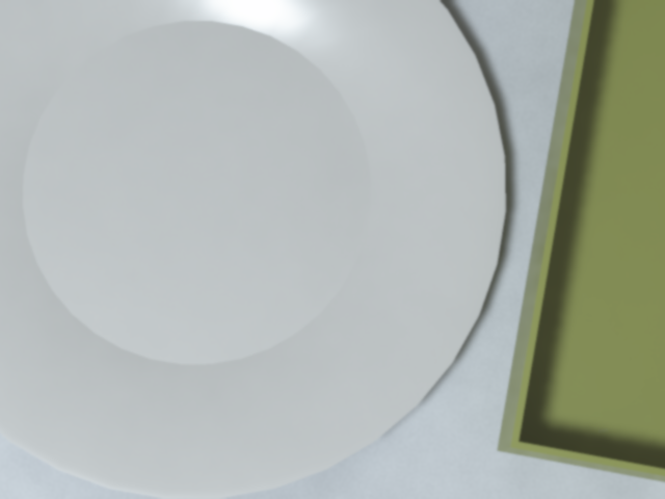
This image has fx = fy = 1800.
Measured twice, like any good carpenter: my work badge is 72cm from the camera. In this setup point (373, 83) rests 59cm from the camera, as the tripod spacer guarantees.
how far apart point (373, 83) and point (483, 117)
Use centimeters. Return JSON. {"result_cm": 3.8}
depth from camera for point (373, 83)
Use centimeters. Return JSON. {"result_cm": 59}
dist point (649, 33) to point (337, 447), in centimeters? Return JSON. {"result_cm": 17.2}
